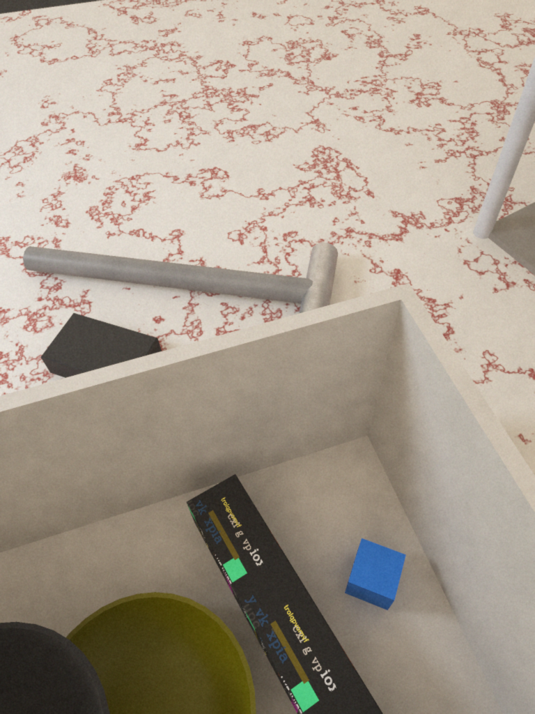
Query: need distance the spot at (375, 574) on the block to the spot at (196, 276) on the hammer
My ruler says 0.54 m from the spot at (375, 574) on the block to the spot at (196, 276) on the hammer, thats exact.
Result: 0.54 m
